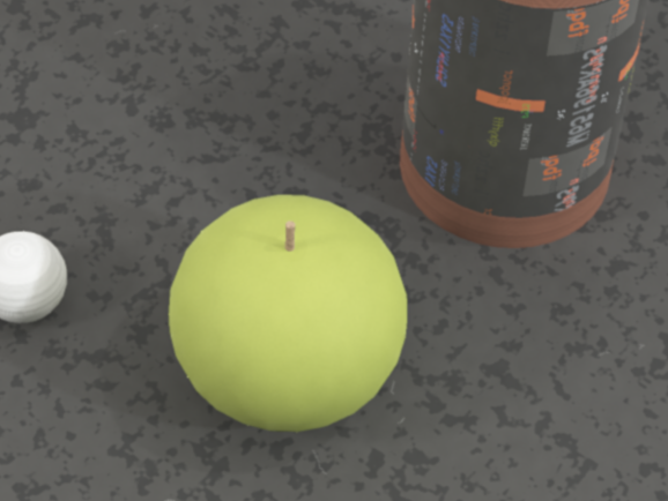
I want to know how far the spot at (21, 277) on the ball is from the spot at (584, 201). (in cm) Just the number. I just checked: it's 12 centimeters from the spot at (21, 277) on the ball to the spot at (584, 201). 12
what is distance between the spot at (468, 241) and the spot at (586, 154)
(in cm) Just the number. 3.5
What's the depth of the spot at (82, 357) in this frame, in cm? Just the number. 43.5
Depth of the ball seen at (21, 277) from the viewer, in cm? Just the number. 42.5
